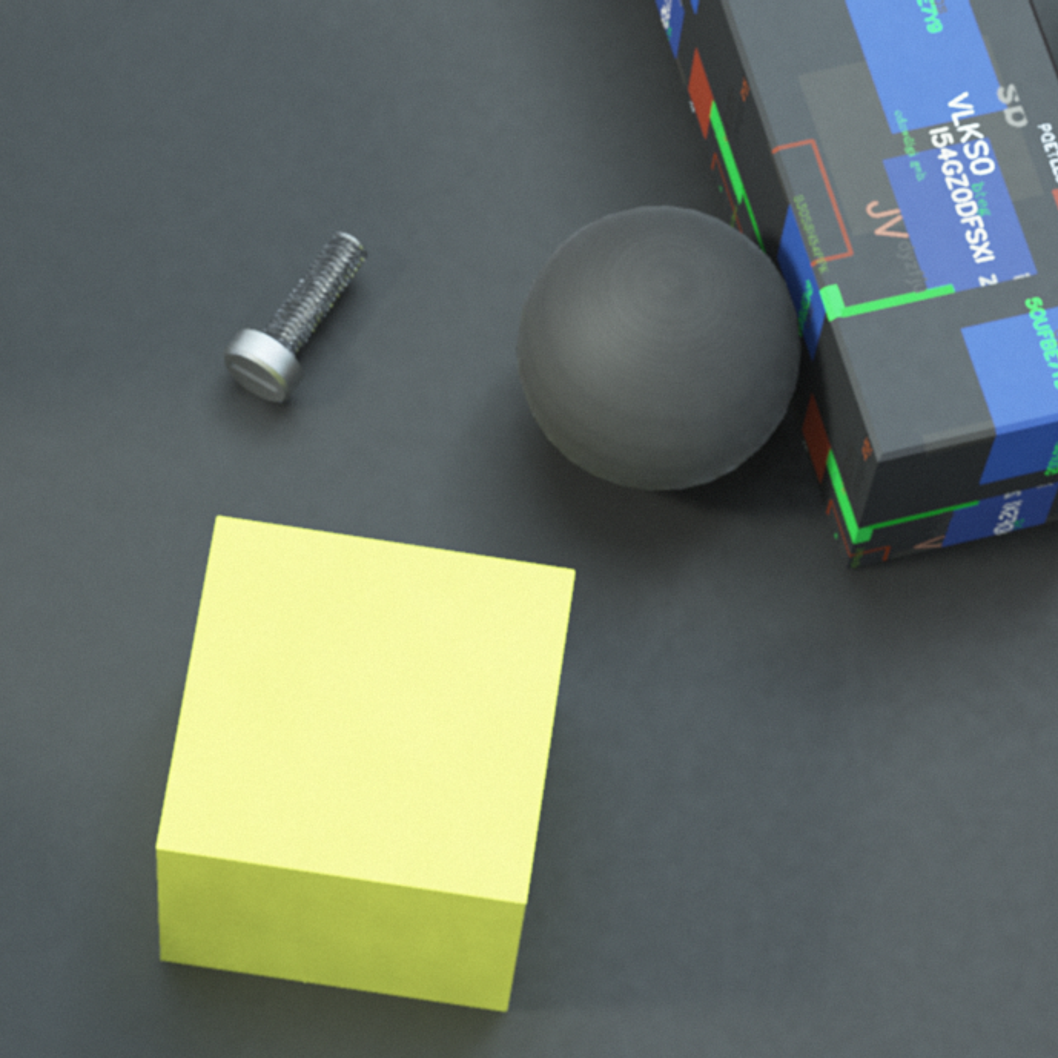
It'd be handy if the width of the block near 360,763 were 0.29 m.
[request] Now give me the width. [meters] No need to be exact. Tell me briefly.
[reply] roughly 0.05 m
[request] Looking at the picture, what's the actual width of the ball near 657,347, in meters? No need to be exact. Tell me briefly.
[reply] 0.04 m, roughly.
